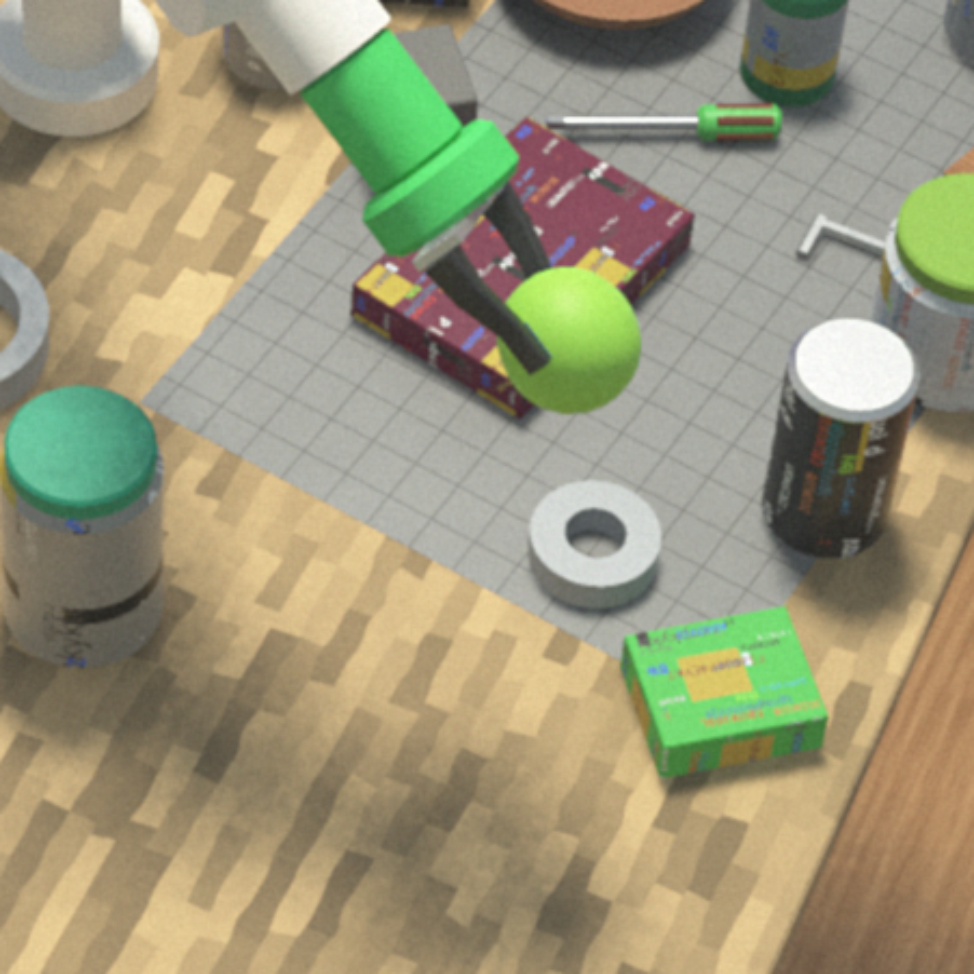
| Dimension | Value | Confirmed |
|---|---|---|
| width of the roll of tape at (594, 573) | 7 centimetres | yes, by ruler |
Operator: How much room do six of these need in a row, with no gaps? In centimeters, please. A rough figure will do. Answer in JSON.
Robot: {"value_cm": 42}
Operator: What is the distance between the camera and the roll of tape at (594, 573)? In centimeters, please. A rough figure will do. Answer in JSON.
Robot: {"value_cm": 224}
